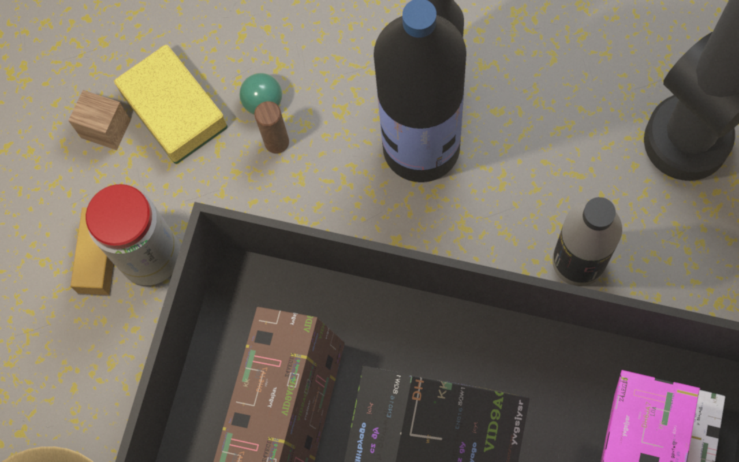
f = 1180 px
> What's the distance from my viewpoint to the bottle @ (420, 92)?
110.1 cm
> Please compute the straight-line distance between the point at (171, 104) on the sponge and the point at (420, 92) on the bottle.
35.4 cm
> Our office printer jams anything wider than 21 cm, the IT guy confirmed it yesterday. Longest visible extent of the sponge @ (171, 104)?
12 cm
